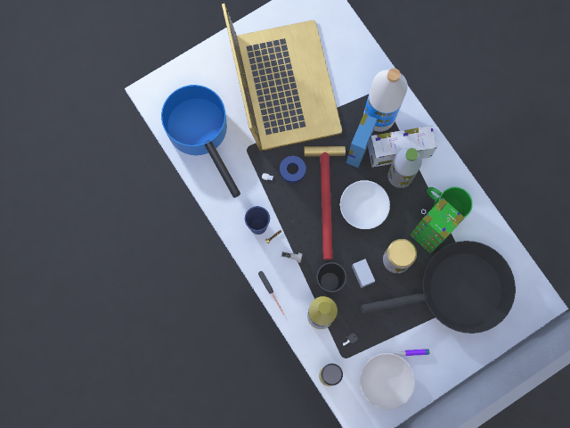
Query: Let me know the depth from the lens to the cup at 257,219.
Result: Around 2.27m.
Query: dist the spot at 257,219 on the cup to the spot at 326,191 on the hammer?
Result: The distance is about 0.2m.
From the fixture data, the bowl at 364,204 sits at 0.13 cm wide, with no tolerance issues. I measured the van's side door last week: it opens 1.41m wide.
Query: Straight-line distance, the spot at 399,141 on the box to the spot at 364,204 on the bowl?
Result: 0.19m or so.
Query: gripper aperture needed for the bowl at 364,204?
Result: That 0.13 cm doesn't fit this picture. I'd estimate 0.13m.
